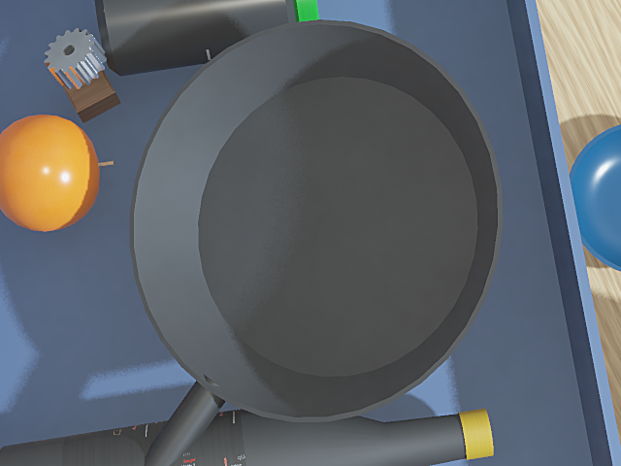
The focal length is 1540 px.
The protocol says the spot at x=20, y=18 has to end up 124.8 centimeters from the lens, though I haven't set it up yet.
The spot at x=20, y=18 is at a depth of 106.4 centimeters.
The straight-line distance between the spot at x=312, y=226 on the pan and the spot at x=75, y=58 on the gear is 18.7 centimeters.
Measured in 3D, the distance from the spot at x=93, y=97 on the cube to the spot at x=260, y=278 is 17.2 centimeters.
